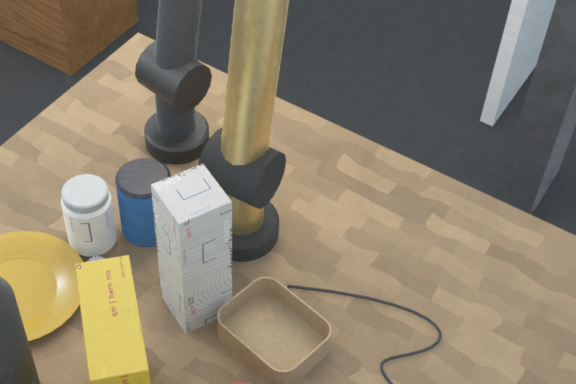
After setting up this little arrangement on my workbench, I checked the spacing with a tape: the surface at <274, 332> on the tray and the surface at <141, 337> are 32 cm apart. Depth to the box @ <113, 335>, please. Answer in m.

1.068

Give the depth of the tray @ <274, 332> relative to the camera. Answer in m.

1.352

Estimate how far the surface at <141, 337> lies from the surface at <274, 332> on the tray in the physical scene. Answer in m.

0.32

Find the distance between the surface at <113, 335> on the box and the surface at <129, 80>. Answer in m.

0.73

